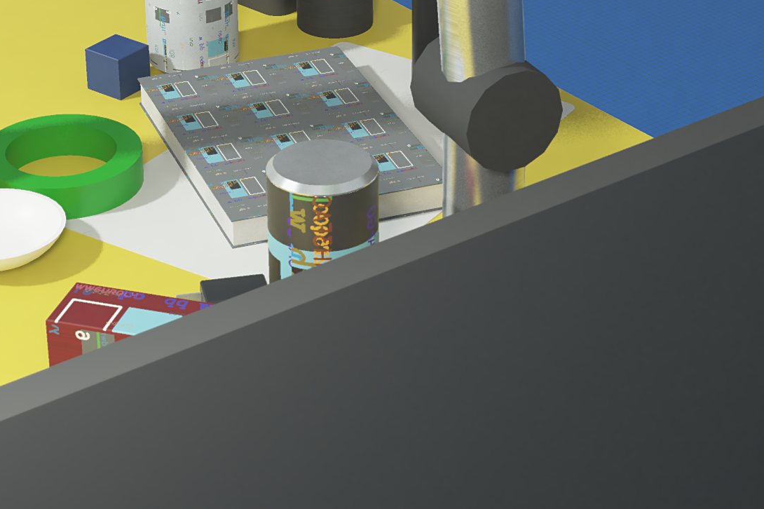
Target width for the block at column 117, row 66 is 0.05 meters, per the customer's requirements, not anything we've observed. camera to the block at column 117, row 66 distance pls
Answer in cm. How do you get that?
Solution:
True size ≈ 4.6 cm
Edge pixels: (86, 68), (149, 65)
Apparent size = √((149 - 86)² + (68 - 65)²) = 63 px
Focal length ≈ 2310 px
Distance = focal length × true size / apparent size = 2310 × 4.6 / 63 = 168.7 cm
